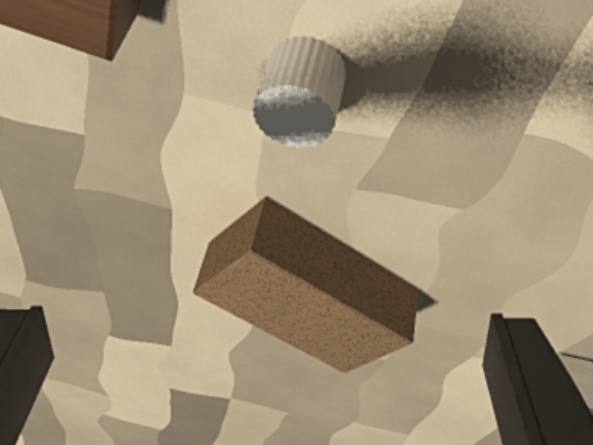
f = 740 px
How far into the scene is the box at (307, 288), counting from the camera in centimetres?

26.5

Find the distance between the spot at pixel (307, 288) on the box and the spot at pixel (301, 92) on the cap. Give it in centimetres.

8.9

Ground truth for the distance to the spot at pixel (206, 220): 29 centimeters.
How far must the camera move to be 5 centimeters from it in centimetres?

24

